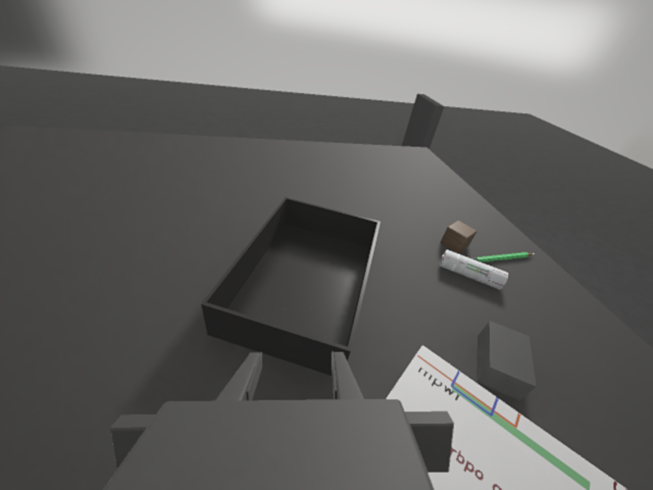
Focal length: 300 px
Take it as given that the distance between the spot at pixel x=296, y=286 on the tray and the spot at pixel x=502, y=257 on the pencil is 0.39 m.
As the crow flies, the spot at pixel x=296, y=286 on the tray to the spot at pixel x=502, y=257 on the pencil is 0.39 m.
